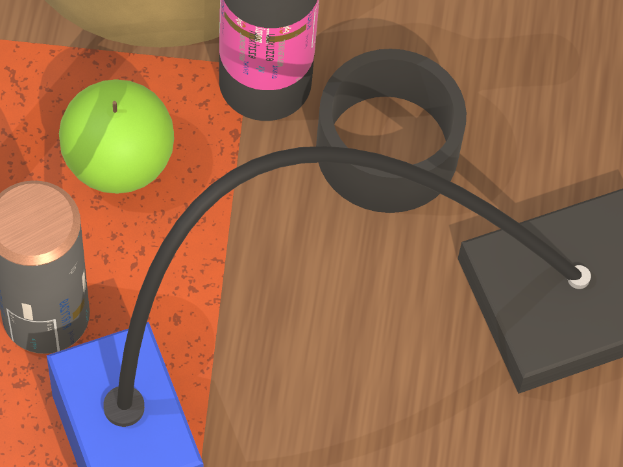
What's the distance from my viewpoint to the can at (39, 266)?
Looks like 1.31 m.

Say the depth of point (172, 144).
The depth is 1.46 m.

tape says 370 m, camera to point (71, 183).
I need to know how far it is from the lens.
About 1.48 m, going by the photo. Is 370 m a typo?

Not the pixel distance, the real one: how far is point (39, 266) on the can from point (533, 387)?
roughly 0.32 m

